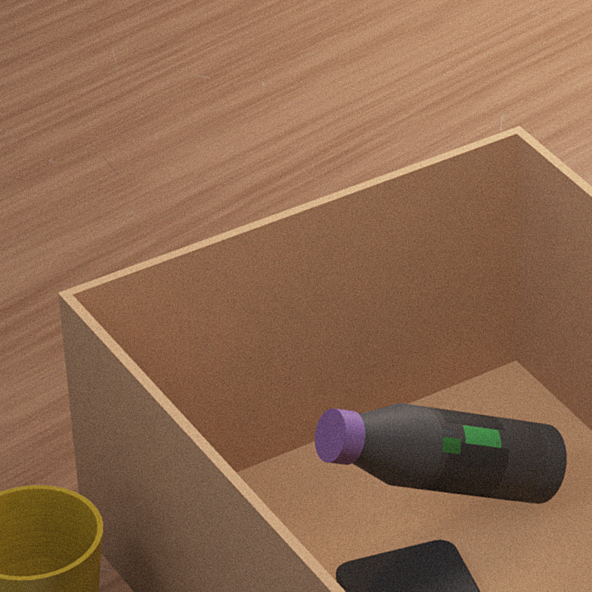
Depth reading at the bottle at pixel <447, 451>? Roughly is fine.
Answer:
179 cm.
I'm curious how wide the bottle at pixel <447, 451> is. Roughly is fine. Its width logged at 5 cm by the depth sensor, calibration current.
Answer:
5 cm.
